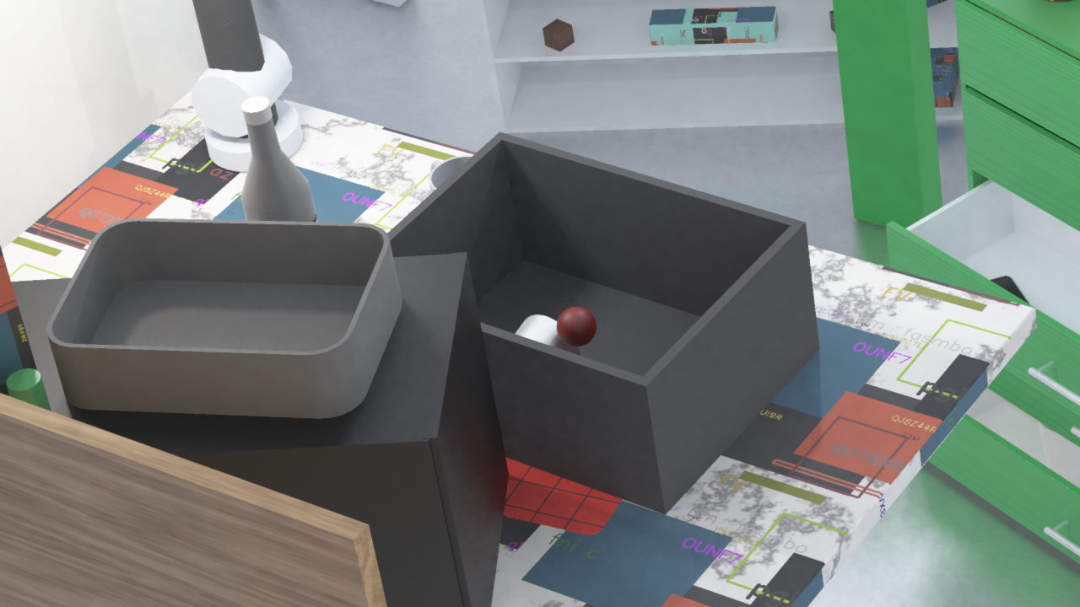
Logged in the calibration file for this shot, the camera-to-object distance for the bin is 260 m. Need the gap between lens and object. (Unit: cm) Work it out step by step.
260 m can't be right, so I'll go by the picture.
Actual span ~ 32.9 cm
Endpoints: (53, 313), (396, 321)
Apparent span = sqrt((396 - 53)**2 + (321 - 313)**2) = 343 px
Focal length ~ 3320 px
Distance from the camera = focal length * actual span / apparent span = 3320 * 32.9 / 343 = 318.4 cm
